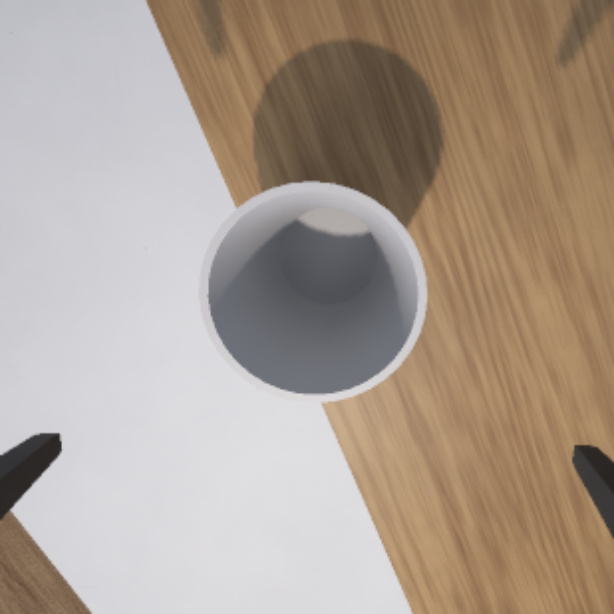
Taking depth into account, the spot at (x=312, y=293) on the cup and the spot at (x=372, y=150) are 75 mm apart.
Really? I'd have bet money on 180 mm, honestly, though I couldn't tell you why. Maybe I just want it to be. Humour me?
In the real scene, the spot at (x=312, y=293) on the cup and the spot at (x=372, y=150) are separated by 75 mm, point to point.
